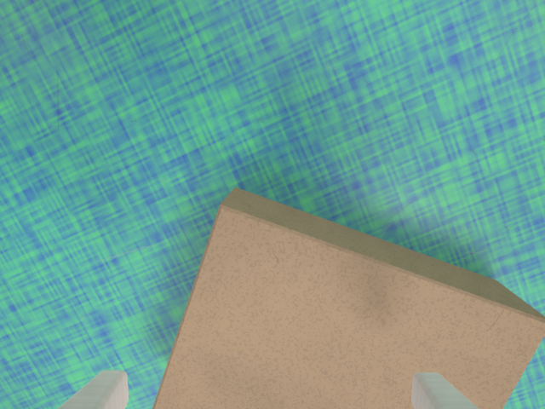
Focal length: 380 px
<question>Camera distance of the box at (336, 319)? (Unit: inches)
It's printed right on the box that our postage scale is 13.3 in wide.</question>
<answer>4.3</answer>
